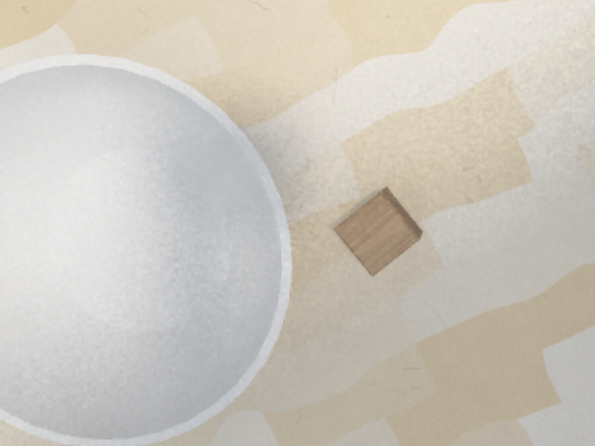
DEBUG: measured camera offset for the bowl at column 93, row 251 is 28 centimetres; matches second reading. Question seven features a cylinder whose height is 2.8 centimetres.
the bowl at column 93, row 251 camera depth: 28 centimetres
